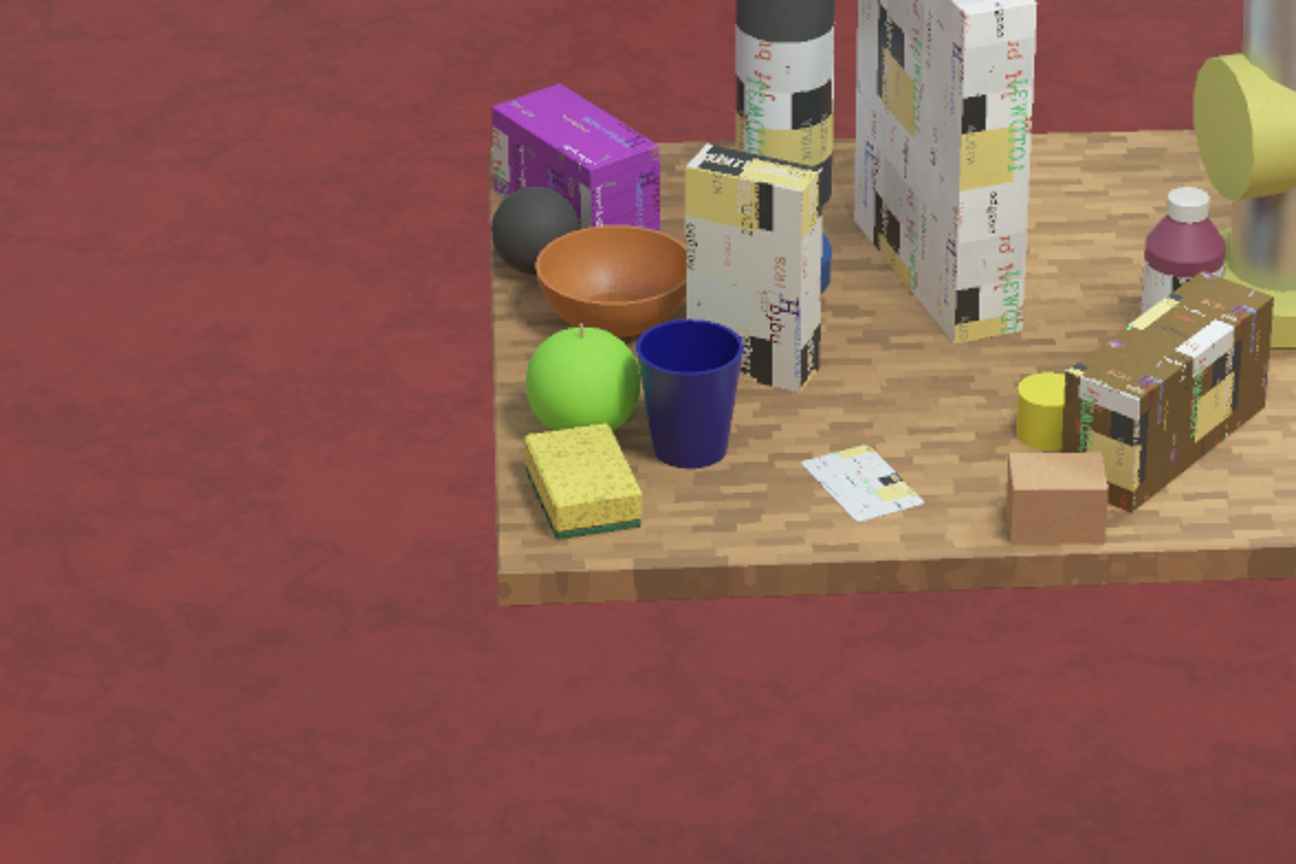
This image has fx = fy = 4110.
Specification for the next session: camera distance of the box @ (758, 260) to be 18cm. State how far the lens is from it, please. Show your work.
True span ≈ 17.3 cm
Edge pixels: (754, 154), (754, 381)
Span in pixels = 381 − 154 = 227 px
Distance from the camera = focal length × true span ÷ span in pixels = 4110 × 17.3 ÷ 227 = 313.2 cm
